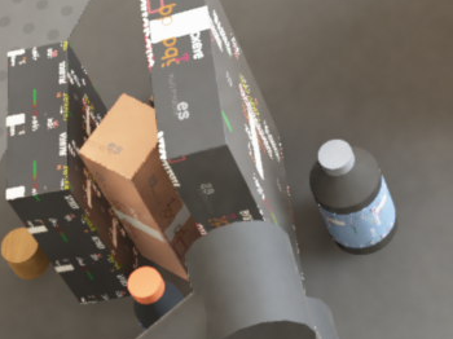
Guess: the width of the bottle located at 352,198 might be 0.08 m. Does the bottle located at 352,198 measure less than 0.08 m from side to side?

yes

